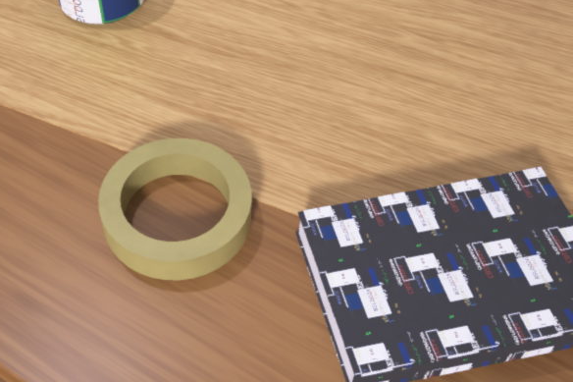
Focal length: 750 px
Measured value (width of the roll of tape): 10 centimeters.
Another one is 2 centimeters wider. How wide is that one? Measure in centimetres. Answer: 12 centimeters
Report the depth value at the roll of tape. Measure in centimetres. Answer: 47 centimeters
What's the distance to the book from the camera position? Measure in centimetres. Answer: 45.2 centimeters
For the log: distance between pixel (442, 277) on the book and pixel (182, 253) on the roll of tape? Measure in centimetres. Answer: 16 centimeters
